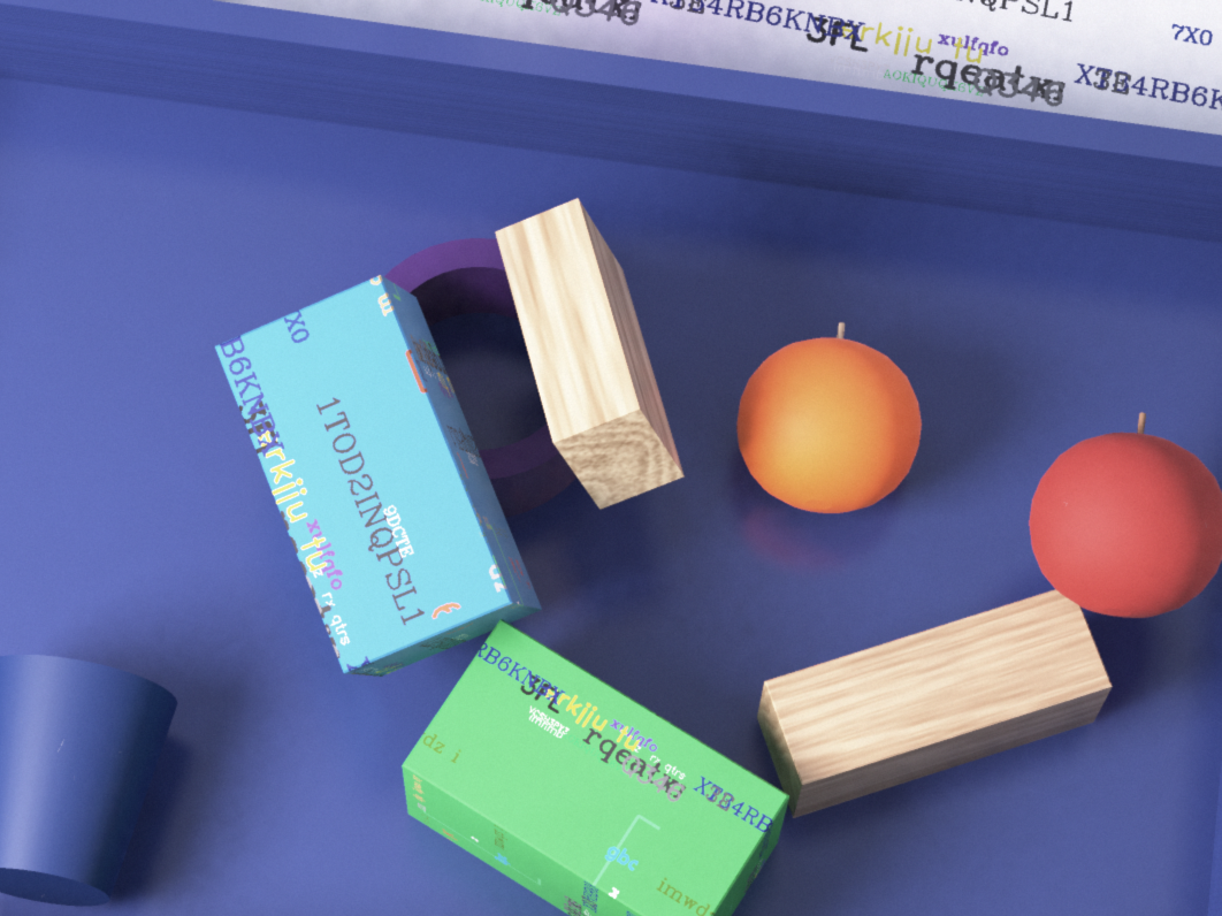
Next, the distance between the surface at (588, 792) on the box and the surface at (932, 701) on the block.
0.4 feet
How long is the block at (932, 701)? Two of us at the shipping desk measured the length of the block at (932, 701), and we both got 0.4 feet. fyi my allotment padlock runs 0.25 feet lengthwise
0.4 feet
